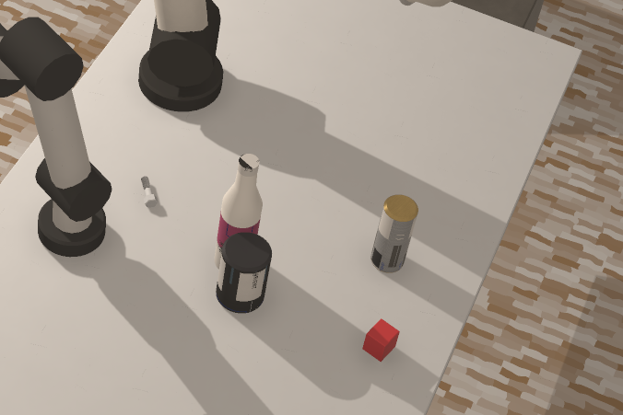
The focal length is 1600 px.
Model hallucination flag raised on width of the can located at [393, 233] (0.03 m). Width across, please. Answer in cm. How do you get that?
Distance from the camera ≈ 243.1 cm
Edge pixels: (378, 229), (410, 238)
Size in pixels = √((410 − 378)² + (238 − 229)²) = 33 px
Physical size = distance from the camera × size in pixels / focal length = 243.1 × 33 / 1600 = 5.0 cm
